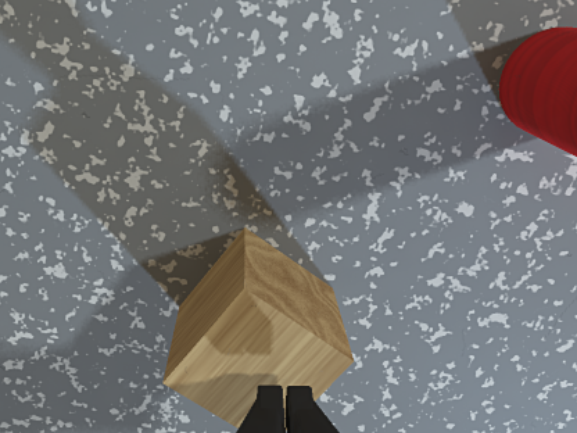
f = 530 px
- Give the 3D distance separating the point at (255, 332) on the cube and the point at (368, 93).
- Approx. 0.075 meters.
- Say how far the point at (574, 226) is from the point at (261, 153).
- Approx. 0.104 meters.
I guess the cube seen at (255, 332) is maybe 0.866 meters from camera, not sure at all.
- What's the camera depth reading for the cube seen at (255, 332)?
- Approx. 0.142 meters.
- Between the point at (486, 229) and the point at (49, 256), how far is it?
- Approx. 0.142 meters.
